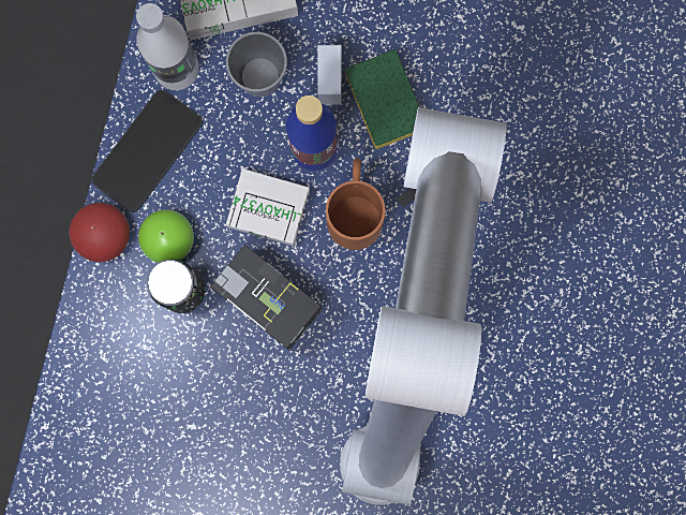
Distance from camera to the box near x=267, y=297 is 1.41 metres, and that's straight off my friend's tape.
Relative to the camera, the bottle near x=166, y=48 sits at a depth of 1.36 metres.
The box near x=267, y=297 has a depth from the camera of 1.41 metres.
